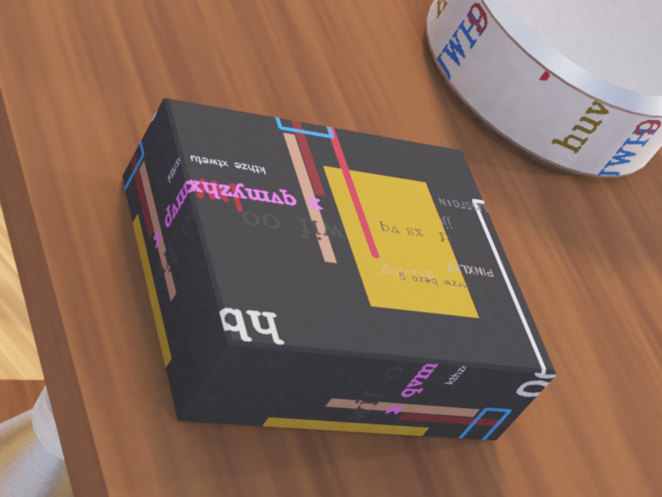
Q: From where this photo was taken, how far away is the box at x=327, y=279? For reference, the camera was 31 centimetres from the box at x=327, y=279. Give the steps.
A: Distance from the camera = 31.0 cm (as stated)
There's nothing to calculate: the depth is 31.0 cm.
